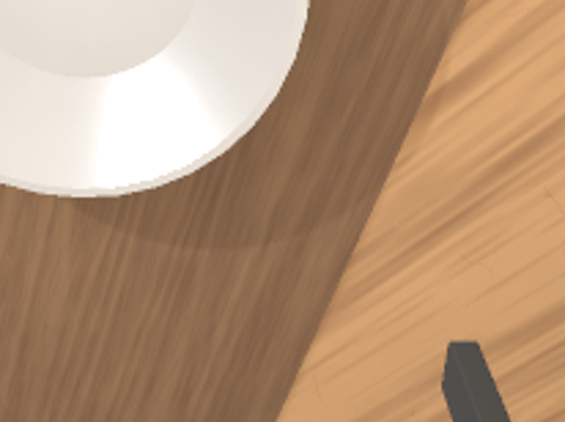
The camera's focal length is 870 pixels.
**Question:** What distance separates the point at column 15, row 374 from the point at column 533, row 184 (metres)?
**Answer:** 0.203 meters

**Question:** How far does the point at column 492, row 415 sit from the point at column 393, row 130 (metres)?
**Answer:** 0.14 meters

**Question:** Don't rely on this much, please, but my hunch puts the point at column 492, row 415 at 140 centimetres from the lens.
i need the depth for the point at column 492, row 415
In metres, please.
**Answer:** 0.145 meters

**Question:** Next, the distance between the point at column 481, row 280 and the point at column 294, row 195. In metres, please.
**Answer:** 0.069 meters

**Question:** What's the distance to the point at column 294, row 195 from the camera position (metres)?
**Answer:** 0.287 meters

